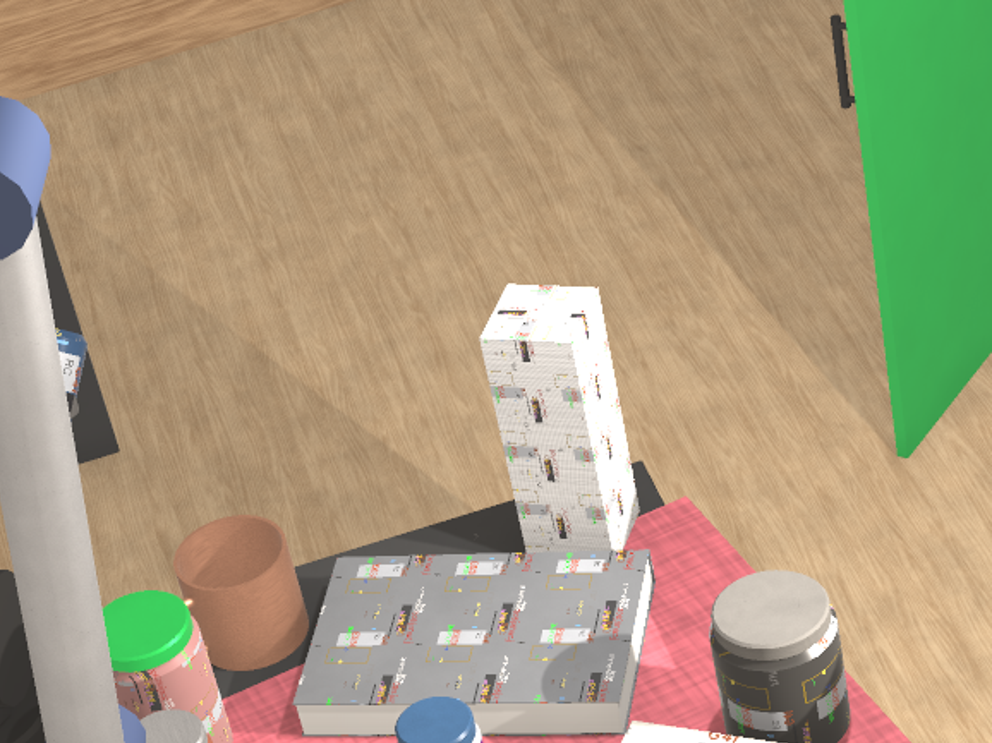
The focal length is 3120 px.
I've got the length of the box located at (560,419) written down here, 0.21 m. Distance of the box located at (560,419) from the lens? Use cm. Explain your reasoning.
Real size = 21.0 cm (as stated)
Opposite edges: (533, 285), (583, 550)
Apparent size = sqrt((583 - 533)^2 + (550 - 285)^2) = 270 px
Depth = focal length * real size / apparent size = 3120 * 21.0 / 270 = 242.7 cm
